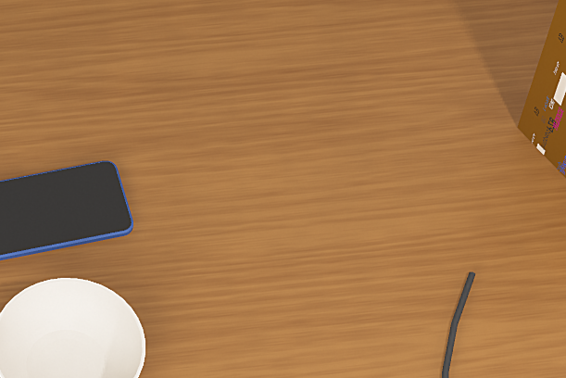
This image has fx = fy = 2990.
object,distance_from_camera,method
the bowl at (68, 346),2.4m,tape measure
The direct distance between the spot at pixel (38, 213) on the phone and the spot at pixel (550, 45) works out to 0.4m.
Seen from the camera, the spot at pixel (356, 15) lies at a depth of 2.6m.
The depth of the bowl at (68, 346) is 2.4m.
